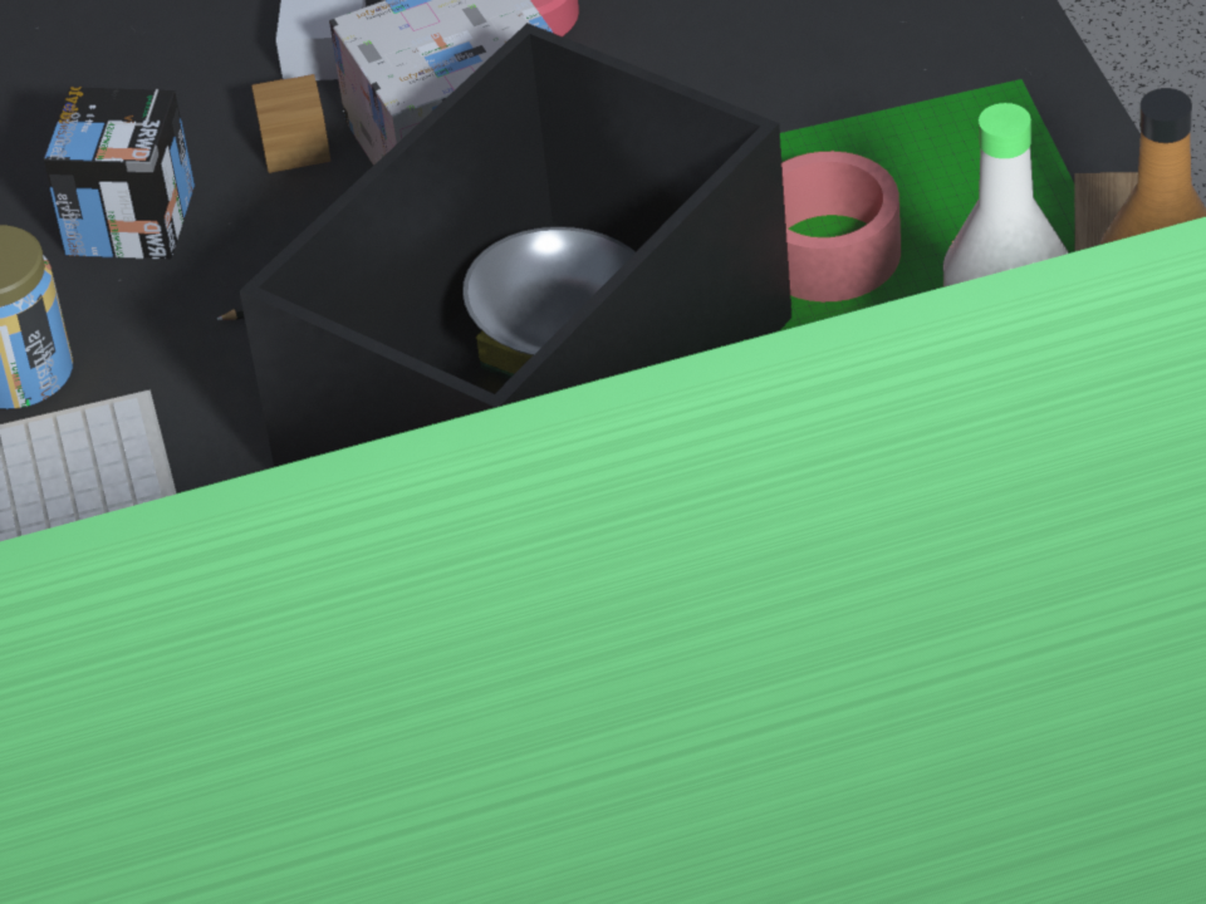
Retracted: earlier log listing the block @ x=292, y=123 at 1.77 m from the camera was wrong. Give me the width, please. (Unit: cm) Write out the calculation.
Depth ~ 284.3 cm
Edges: (260, 129), (321, 117)
Size in the image = sqrt((321 - 260)**2 + (129 - 117)**2) = 62 px
Focal length ~ 4100 px
Physical size = depth * size in the image / focal length = 284.3 * 62 / 4100 = 4.3 cm
